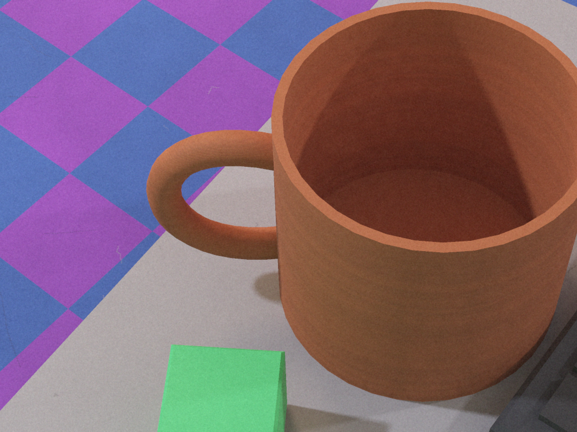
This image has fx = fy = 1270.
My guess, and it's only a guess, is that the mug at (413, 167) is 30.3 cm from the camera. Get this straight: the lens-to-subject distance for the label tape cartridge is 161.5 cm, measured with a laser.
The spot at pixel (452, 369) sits 35.8 cm from the camera.
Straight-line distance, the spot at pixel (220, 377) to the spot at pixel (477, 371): 7.5 cm.
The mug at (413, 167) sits 41.8 cm from the camera.
